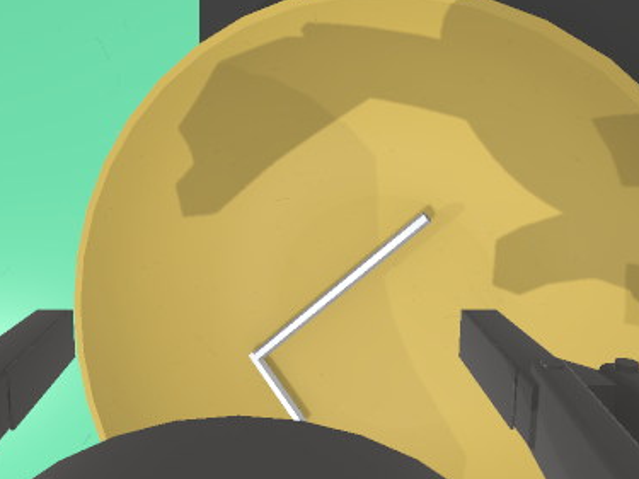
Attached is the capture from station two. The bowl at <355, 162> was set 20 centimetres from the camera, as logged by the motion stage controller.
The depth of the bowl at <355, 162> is 20 centimetres.
